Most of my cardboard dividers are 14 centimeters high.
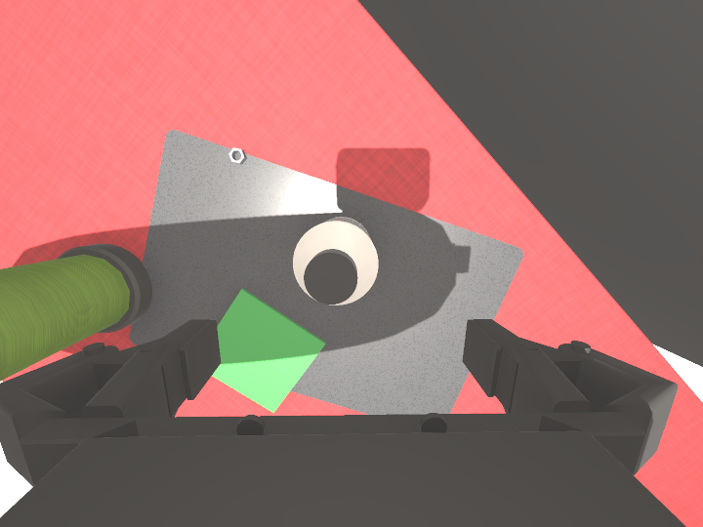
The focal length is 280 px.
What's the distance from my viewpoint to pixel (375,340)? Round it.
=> 30 centimeters
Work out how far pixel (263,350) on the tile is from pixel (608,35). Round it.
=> 51 centimeters
